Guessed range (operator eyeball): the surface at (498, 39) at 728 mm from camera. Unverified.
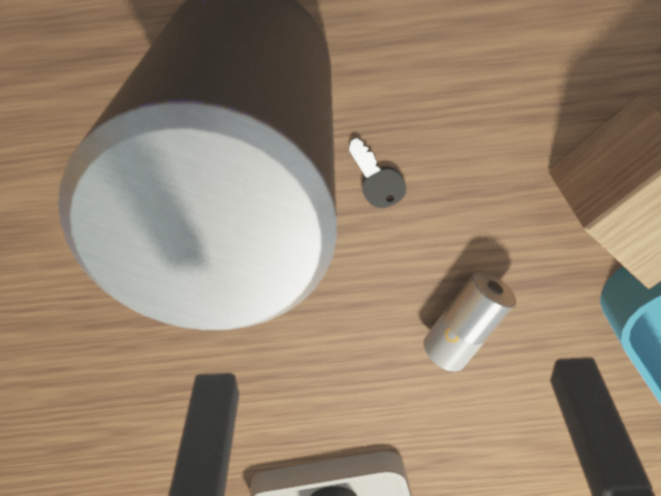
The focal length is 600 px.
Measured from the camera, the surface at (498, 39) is 236 mm away.
